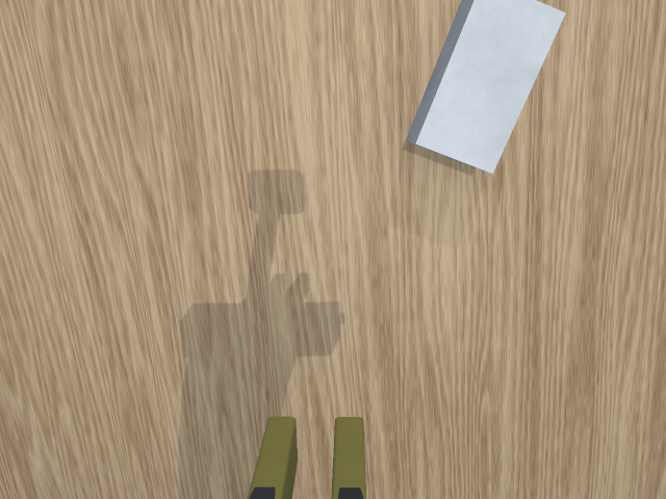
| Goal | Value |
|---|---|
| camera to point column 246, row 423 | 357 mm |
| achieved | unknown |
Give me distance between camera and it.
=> It's roughly 462 mm from the lens.
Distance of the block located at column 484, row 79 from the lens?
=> It's roughly 337 mm from the lens.
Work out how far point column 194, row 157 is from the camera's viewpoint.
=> Roughly 396 mm.
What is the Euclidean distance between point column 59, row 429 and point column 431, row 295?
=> About 366 mm.
